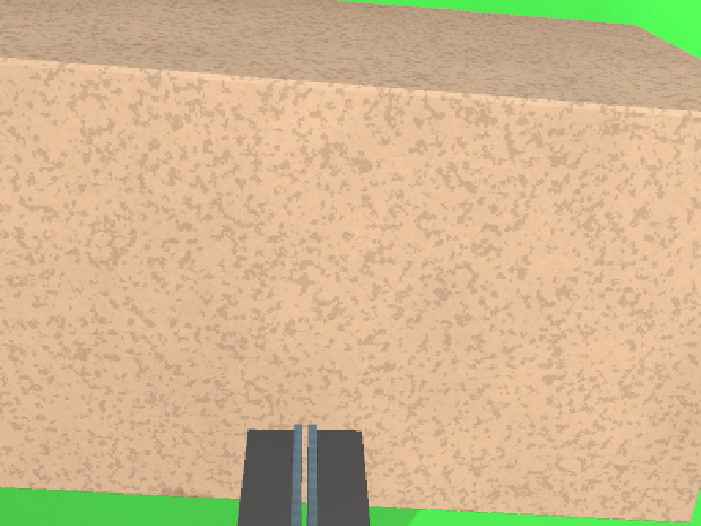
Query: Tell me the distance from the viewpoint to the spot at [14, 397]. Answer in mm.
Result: roughly 156 millimetres
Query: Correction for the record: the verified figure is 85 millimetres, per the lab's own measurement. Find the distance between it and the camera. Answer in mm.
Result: 85 millimetres
